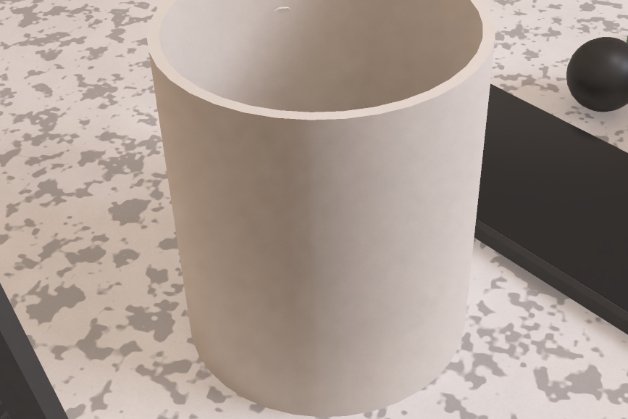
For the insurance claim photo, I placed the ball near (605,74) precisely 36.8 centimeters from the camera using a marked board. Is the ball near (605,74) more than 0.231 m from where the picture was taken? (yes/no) yes
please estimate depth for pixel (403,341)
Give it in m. 0.26 m
